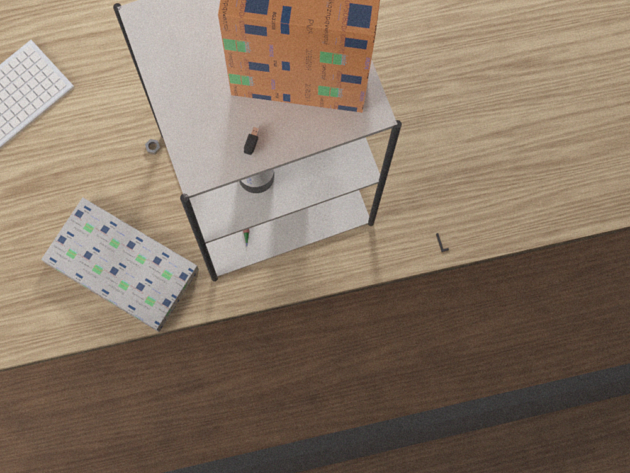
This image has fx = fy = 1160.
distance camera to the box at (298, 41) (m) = 1.41
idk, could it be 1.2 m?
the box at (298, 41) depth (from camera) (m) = 1.41
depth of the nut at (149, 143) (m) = 2.24
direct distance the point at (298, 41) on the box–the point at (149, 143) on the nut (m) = 0.88
